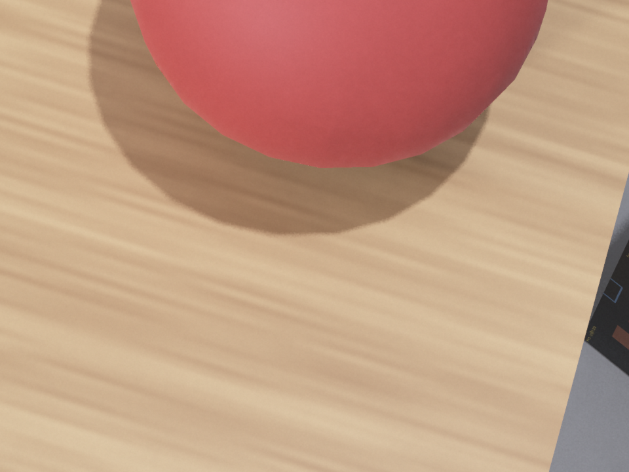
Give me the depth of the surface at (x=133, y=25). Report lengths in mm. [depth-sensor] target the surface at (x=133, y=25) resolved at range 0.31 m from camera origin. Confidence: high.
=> 310mm
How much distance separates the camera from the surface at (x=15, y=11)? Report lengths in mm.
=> 309mm
